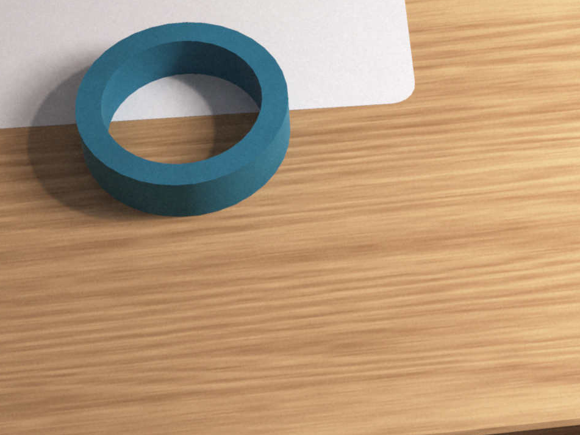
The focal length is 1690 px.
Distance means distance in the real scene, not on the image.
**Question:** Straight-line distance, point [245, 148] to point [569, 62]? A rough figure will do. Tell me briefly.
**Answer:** 17 centimeters

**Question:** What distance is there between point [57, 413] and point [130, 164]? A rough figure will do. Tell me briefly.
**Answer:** Looks like 12 centimeters.

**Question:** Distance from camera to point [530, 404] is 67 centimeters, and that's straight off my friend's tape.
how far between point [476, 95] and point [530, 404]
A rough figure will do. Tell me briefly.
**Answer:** Straight line: 16 centimeters.

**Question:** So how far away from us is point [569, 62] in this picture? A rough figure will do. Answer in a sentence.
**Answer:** The camera is 78 centimeters from point [569, 62].

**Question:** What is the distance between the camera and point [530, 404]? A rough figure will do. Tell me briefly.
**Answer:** 67 centimeters from the camera.

